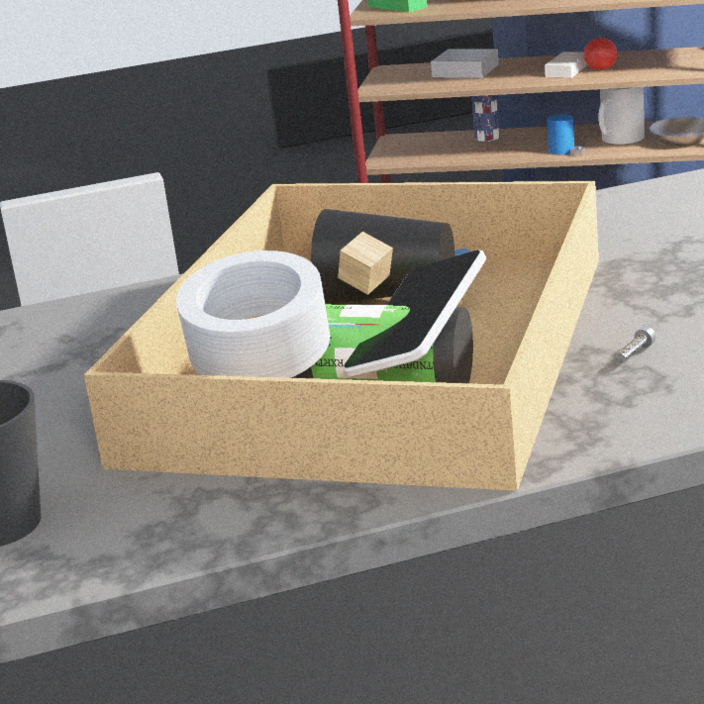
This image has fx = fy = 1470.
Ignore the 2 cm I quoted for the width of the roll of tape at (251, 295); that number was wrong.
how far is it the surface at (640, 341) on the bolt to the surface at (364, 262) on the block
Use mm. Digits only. 225
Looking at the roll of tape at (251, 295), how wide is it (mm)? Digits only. 100
